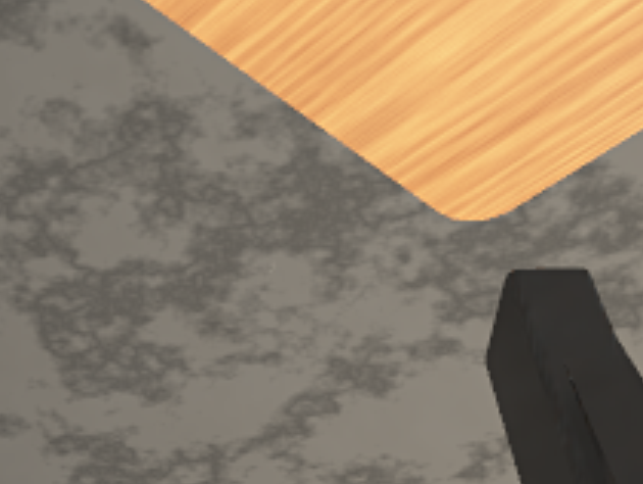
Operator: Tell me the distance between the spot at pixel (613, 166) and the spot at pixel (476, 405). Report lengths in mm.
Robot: I get 111 millimetres.
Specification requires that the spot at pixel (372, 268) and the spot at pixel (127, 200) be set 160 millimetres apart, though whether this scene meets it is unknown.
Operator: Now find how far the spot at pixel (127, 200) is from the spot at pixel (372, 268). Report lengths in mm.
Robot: Looks like 74 millimetres.
